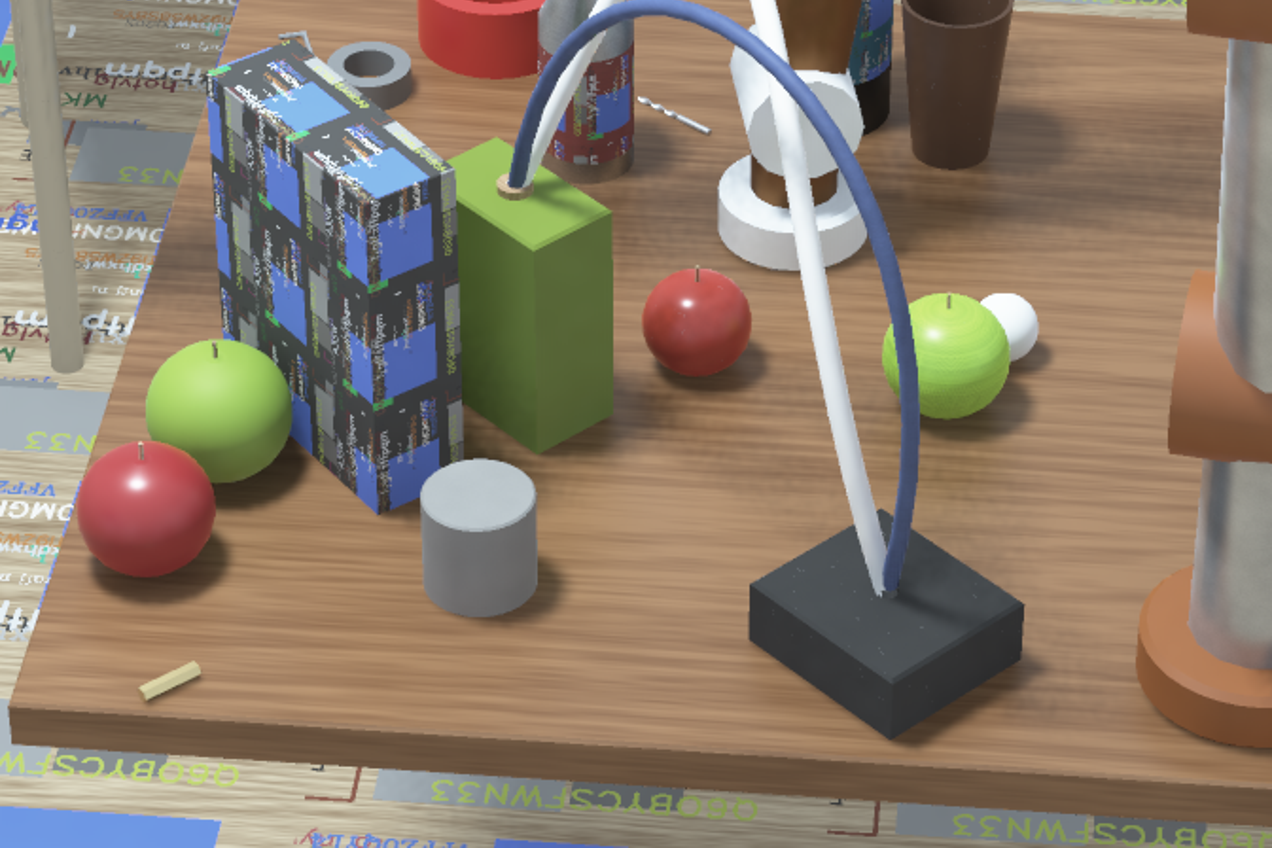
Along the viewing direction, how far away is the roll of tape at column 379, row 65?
~2.83 metres
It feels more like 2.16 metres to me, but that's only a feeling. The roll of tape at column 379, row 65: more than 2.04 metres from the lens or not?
yes
